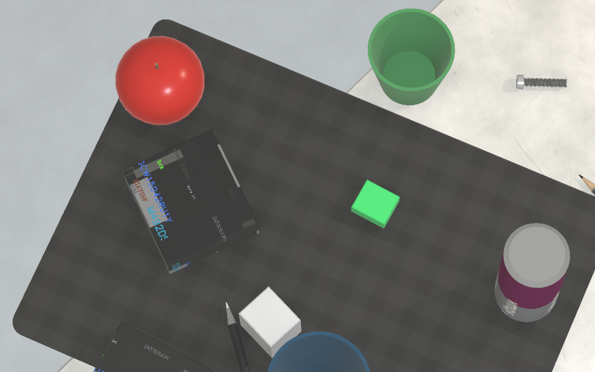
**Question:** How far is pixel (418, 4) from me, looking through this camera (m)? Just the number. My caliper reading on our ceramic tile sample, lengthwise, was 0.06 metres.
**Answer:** 3.13

